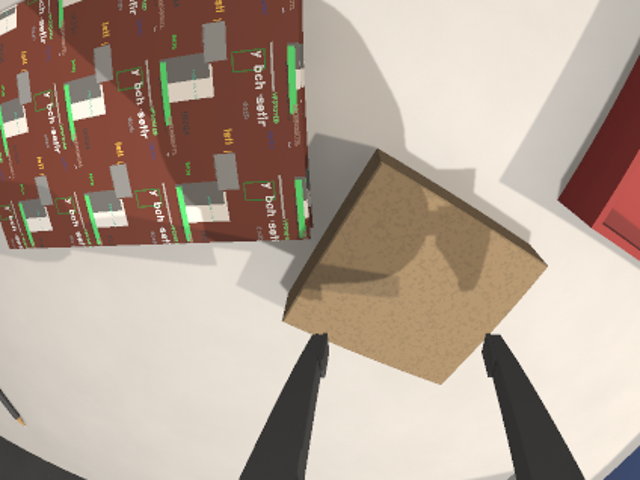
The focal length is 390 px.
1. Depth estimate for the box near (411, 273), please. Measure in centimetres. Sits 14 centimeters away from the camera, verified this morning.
14
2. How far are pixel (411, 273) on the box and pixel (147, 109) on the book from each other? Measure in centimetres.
11.6
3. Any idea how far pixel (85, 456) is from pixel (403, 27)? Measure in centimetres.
40
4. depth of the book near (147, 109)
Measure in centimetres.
12.8
